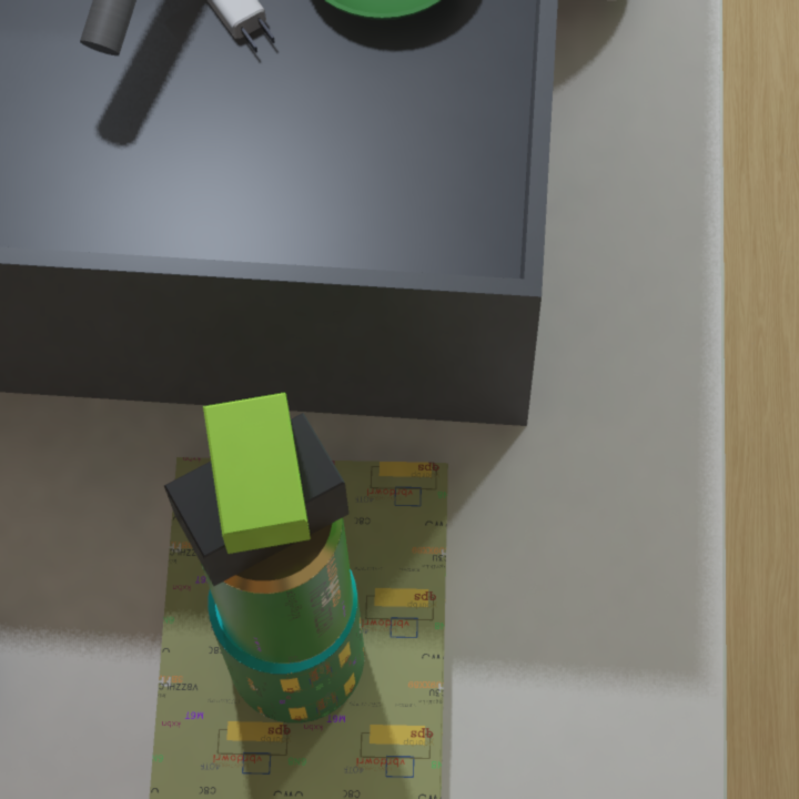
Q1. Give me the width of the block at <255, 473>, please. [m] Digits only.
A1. 0.034

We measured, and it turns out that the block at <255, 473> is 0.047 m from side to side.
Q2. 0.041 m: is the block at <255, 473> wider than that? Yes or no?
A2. yes

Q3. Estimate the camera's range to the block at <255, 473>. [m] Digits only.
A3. 1.065

